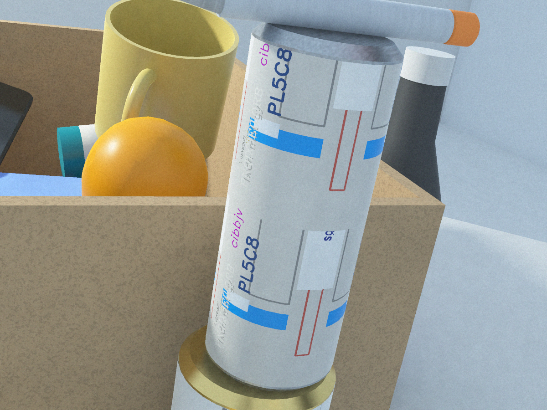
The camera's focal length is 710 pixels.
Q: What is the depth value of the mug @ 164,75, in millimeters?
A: 454 millimeters
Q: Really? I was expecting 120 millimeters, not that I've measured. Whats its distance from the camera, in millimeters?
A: 454 millimeters
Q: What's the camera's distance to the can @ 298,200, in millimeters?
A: 237 millimeters
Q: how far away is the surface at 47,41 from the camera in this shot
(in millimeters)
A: 626 millimeters
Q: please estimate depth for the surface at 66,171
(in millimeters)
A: 515 millimeters
